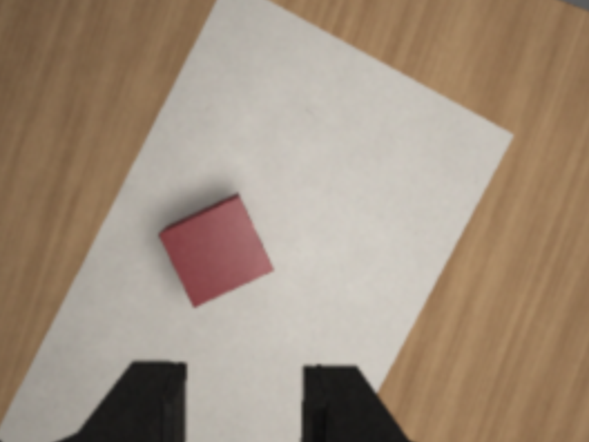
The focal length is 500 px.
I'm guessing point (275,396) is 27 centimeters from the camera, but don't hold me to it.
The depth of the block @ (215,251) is 31.8 centimeters.
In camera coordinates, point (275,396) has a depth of 37.9 centimeters.
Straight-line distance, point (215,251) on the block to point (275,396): 13.1 centimeters.
